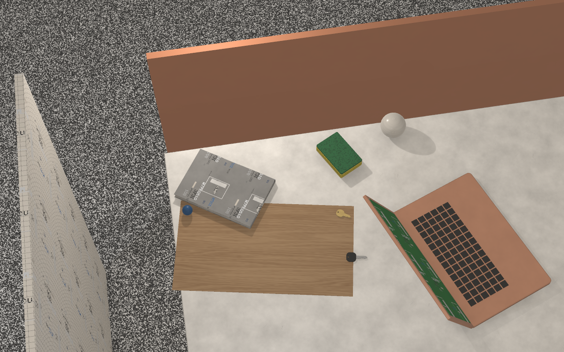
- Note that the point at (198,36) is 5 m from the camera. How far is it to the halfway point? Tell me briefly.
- That comes to 2.5 m.
